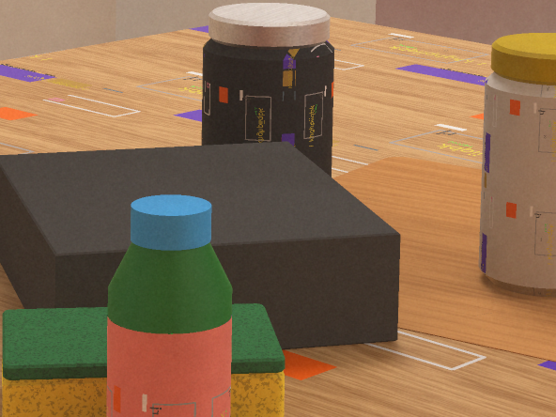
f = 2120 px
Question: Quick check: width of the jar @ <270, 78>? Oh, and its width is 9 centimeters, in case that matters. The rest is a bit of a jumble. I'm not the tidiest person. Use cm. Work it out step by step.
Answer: Real size ~ 9.0 cm, as given
So the width is 9.0 cm.
